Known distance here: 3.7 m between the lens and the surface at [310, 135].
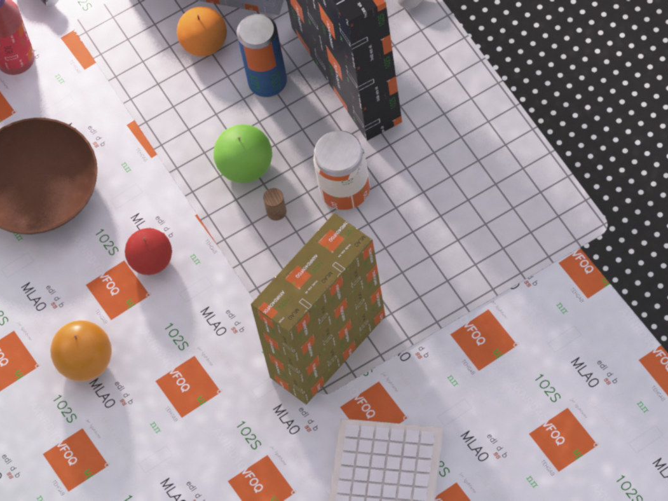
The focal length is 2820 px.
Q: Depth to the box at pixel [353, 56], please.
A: 3.5 m
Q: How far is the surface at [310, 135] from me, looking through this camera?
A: 3.7 m
